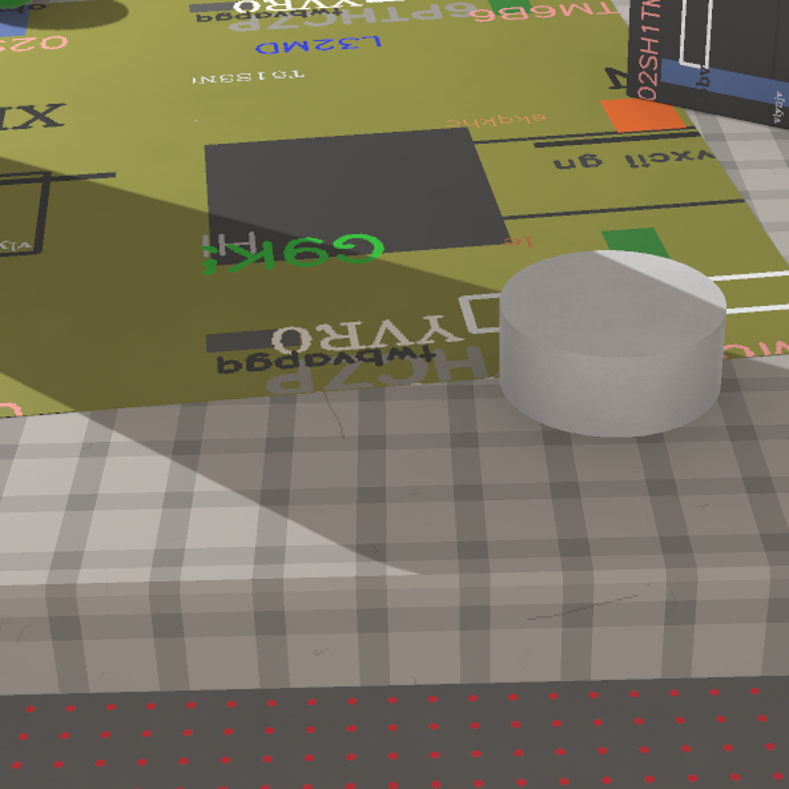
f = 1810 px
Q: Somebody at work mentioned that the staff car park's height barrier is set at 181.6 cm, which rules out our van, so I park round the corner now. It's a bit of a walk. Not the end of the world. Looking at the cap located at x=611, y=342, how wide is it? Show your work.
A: Depth ~ 42.5 cm
Endpoints: (501, 341), (723, 346)
Size in pixels = sqrt((723 - 501)**2 + (346 - 341)**2) = 222 px
True size = depth * size in pixels / focal length = 42.5 * 222 / 1810 = 5.2 cm
